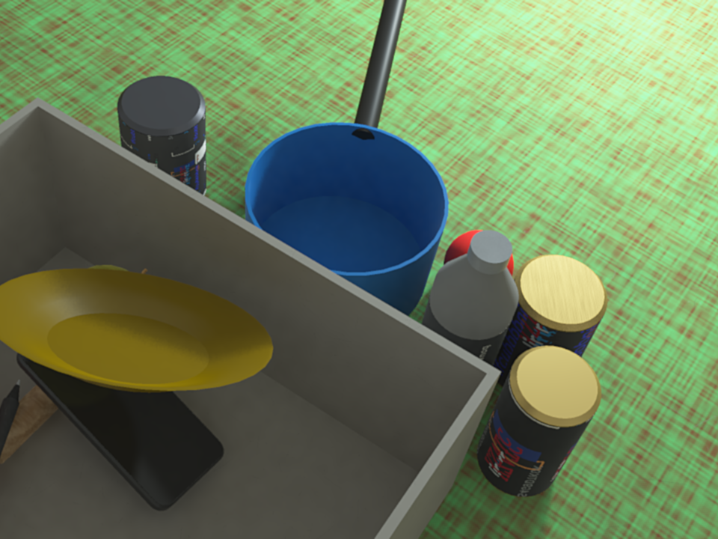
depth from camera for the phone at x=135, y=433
723 millimeters
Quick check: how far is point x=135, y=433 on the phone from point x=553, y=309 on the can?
326 millimeters
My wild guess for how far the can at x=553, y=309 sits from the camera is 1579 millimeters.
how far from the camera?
746 millimeters
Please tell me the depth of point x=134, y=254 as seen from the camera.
799 millimeters
